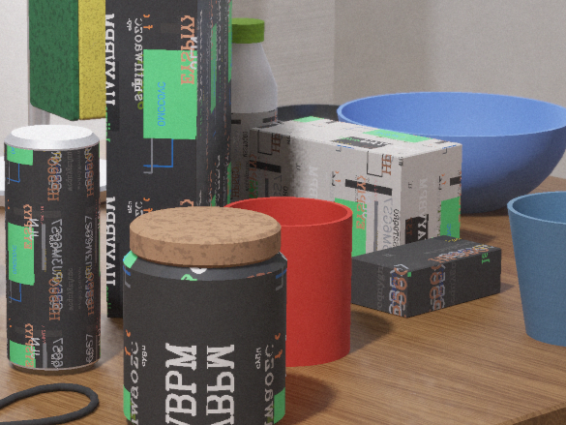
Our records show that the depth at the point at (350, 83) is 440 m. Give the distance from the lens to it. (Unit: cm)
That 440 m doesn't fit this picture. I'd estimate 438 centimetres.
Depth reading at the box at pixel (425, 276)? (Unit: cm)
~154 centimetres
